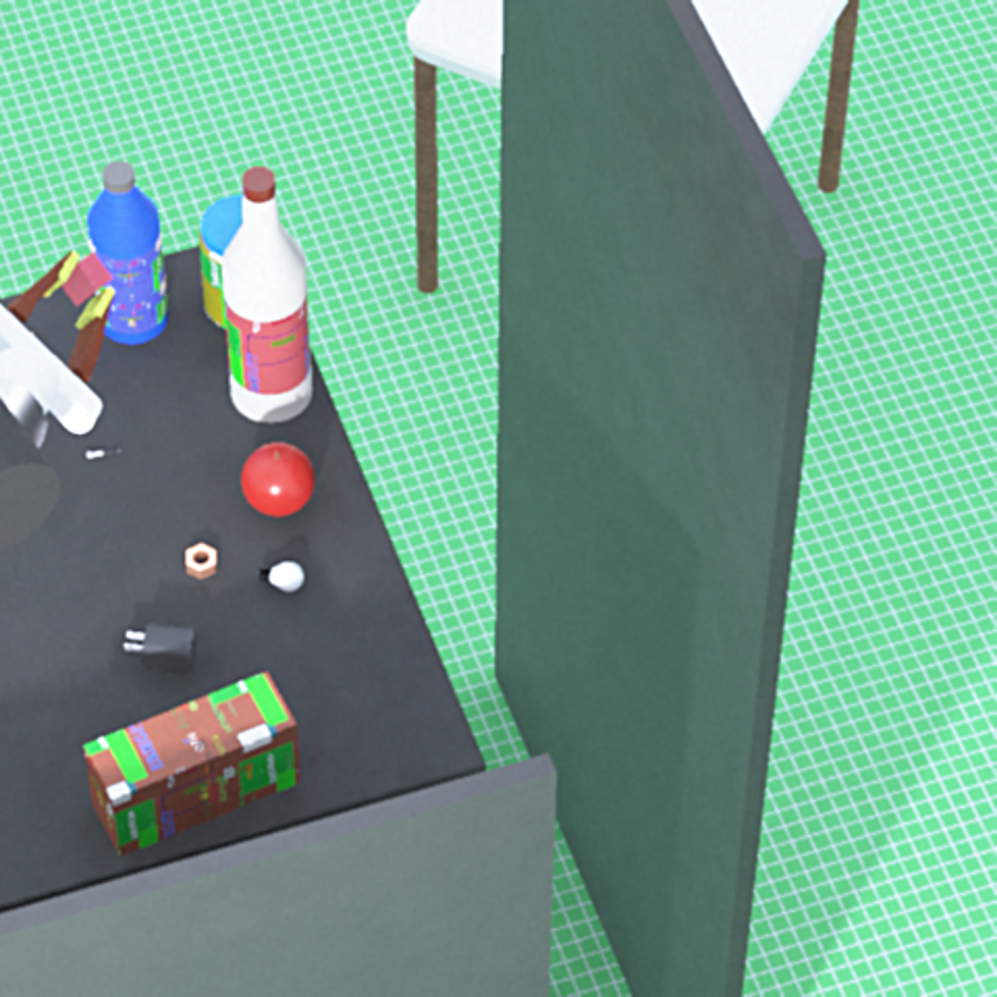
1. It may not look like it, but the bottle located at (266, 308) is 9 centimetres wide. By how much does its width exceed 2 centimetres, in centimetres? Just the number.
7
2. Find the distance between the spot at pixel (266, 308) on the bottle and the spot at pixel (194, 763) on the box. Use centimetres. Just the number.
55
